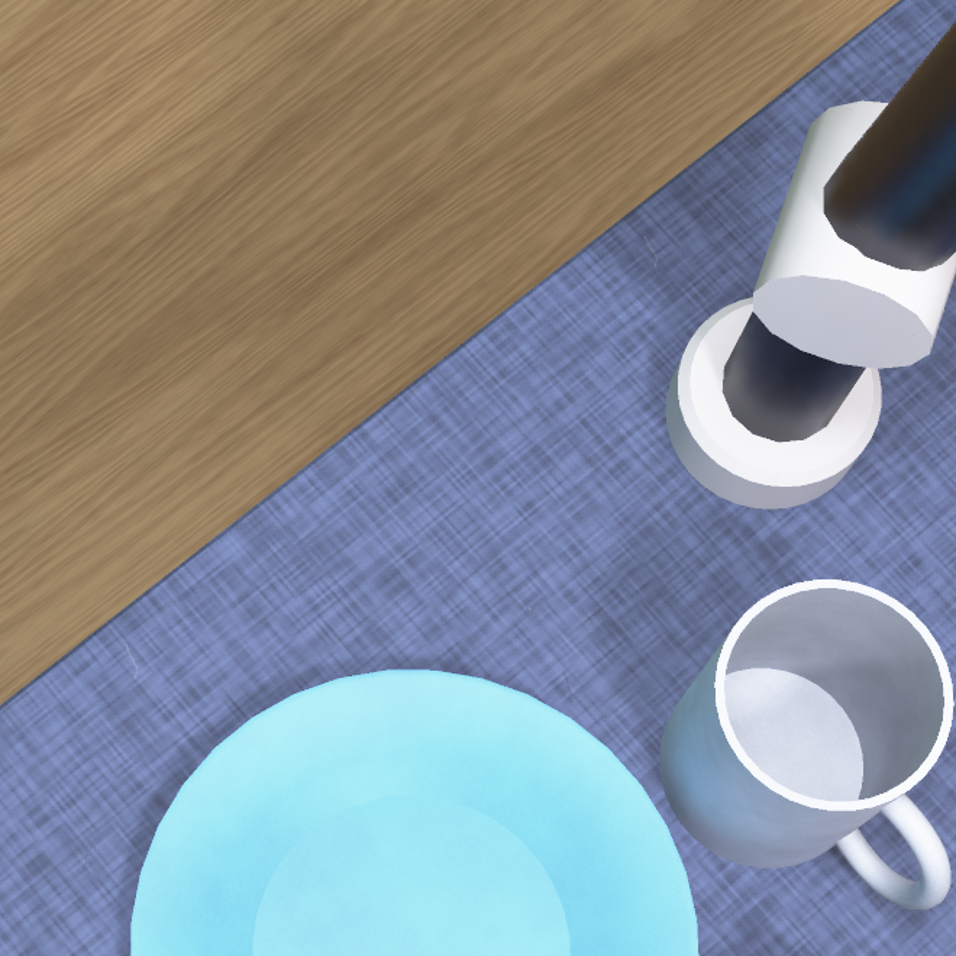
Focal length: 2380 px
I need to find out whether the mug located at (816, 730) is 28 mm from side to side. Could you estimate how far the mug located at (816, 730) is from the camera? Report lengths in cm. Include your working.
Real span ≈ 8.8 cm
Edges: (685, 693), (936, 760)
Apparent span = √((936 − 685)² + (760 − 693)²) = 260 px
Distance from the camera = focal length × real span ÷ apparent span = 2380 × 8.8 ÷ 260 = 80.6 cm
